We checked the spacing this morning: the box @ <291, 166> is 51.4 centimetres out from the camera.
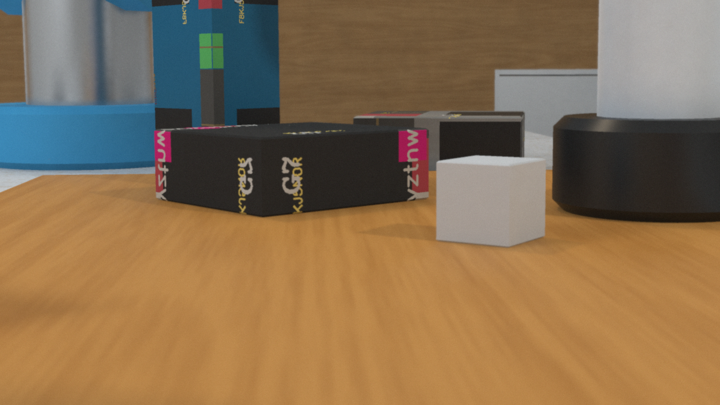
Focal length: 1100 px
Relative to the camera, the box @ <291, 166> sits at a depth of 51.4 centimetres.
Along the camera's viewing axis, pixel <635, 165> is 47.9 centimetres out.
